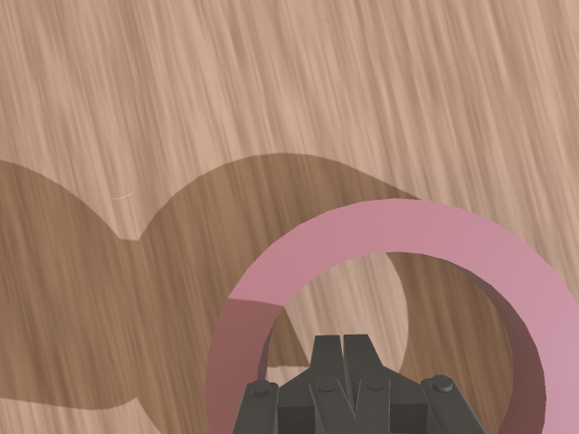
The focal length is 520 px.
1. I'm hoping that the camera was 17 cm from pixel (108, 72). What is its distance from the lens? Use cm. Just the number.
16.9
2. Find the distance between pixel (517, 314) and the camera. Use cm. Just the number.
13.6
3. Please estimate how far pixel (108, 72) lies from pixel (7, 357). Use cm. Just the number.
10
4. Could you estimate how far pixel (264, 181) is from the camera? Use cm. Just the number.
16.4
